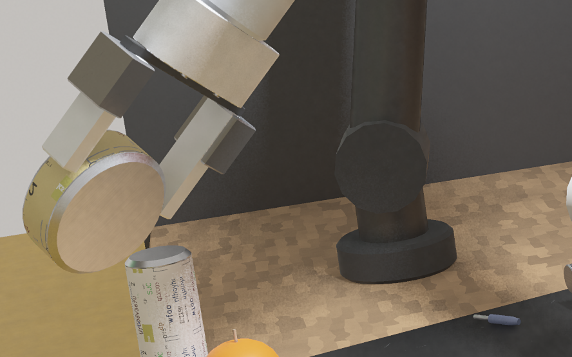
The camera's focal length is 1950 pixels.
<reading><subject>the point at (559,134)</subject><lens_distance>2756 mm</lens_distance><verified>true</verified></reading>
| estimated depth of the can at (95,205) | 1400 mm |
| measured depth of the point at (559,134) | 2756 mm |
